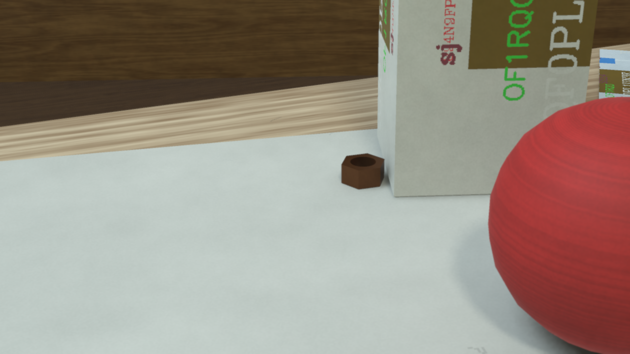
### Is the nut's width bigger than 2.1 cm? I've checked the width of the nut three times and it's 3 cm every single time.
Yes

